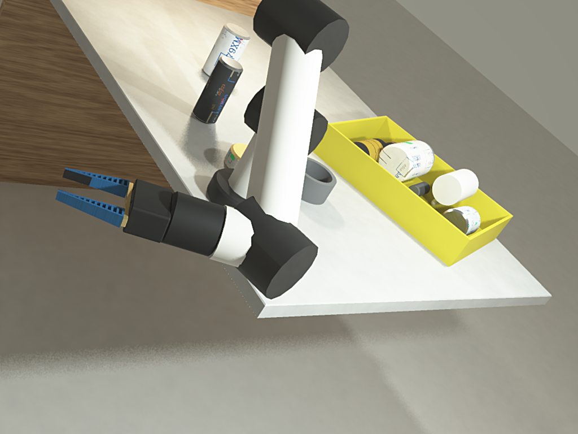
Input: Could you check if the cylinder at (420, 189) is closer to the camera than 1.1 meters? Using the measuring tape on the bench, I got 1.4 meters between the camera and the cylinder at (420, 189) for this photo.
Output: no
